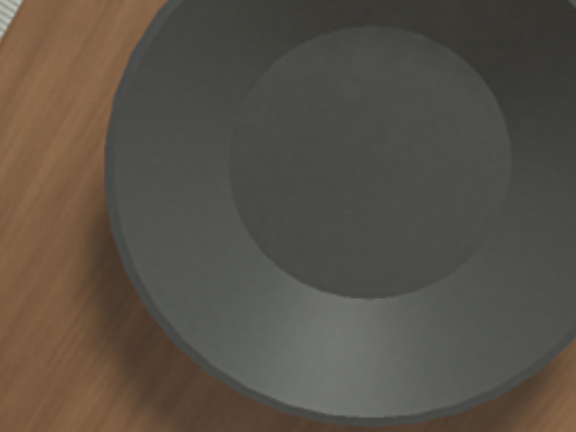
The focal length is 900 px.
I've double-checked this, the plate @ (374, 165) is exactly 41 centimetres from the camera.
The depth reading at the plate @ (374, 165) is 41 centimetres.
